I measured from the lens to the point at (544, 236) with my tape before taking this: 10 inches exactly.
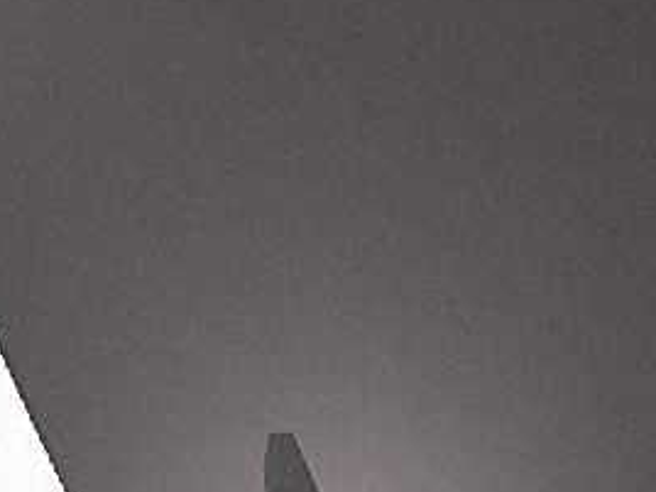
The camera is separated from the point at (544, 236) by 10 inches.
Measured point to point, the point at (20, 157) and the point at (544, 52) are 7.8 inches apart.
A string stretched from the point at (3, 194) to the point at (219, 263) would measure 3.3 inches.
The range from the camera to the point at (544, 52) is 9.6 inches.
